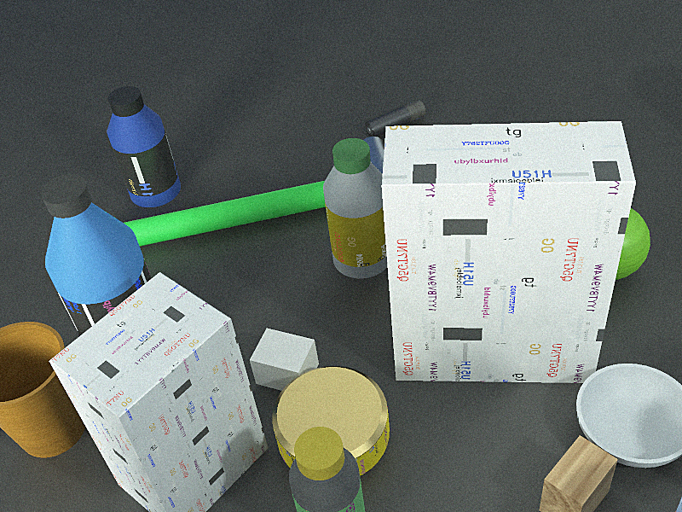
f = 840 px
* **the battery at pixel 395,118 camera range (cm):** 88.1
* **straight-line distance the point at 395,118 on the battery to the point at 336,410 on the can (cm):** 37.3
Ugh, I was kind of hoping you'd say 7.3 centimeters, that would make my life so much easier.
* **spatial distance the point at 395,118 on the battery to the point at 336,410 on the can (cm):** 37.3
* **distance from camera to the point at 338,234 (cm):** 71.9
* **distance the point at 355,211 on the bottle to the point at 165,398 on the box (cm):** 24.8
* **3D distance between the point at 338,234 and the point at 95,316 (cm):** 21.6
